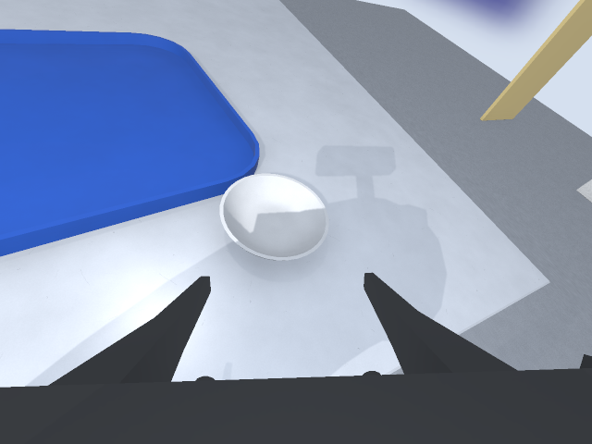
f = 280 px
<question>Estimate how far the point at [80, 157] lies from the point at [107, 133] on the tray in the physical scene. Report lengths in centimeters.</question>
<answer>4 cm.</answer>
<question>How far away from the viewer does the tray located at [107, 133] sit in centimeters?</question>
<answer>29 cm.</answer>
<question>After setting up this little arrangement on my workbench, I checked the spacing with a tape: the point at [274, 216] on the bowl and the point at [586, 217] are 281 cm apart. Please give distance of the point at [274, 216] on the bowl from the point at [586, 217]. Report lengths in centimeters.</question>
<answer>281 cm.</answer>
